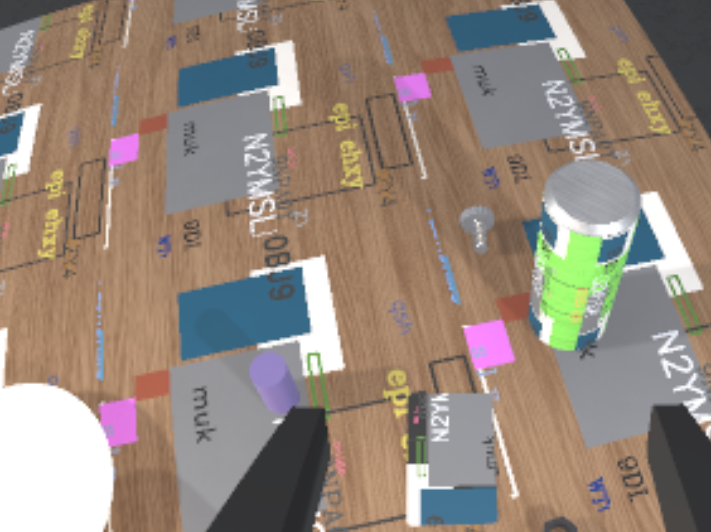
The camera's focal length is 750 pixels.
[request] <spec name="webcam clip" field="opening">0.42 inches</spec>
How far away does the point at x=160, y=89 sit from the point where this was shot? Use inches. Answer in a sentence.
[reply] The point at x=160, y=89 sits about 26.6 inches away.
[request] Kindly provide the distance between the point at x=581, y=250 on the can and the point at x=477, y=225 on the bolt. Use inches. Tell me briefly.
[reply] About 5.7 inches, straight-line.
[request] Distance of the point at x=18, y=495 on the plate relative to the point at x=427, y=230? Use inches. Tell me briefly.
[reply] approx 13.6 inches
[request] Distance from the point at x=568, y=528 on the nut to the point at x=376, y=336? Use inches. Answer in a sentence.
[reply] They're about 7 inches apart.
